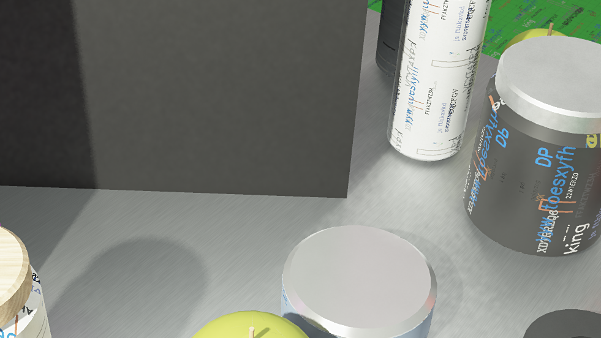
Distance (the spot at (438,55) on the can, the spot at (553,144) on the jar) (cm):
10.3
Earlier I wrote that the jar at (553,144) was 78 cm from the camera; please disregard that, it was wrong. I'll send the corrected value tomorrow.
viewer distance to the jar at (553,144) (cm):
49.8
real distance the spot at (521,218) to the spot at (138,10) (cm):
25.4
